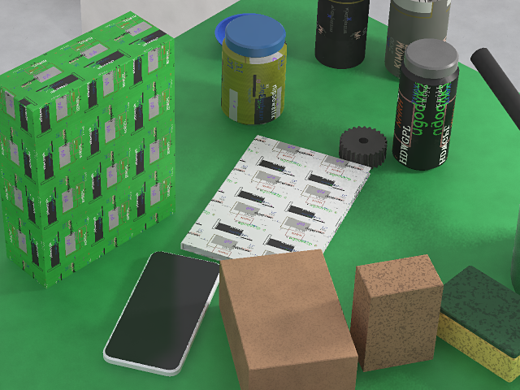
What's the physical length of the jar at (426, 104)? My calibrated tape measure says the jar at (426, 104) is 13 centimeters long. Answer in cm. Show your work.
Real span ≈ 13.0 cm (your figure)
So the length is 13.0 cm.
